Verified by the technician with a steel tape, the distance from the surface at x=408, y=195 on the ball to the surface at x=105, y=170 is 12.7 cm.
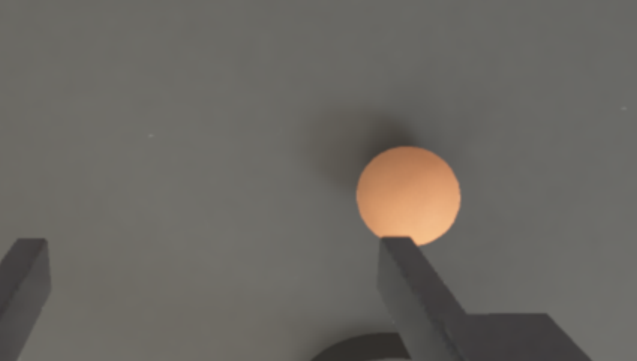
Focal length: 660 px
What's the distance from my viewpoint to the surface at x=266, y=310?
33.1 cm
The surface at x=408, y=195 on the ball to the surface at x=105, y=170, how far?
12.7 cm
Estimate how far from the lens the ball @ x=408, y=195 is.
25.5 cm
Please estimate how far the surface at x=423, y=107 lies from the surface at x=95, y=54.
13.3 cm
